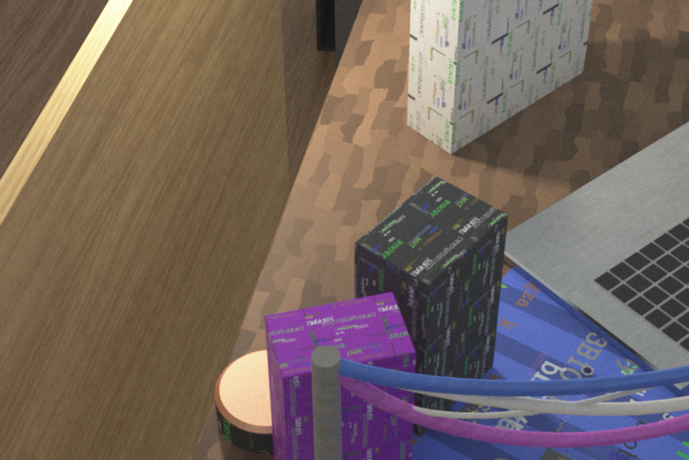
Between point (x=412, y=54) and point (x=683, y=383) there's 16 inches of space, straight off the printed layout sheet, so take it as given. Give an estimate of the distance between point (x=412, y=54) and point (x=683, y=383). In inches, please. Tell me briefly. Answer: Straight line: 16 inches.
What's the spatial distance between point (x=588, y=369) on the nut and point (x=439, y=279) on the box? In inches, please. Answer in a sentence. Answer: I get 8.6 inches.
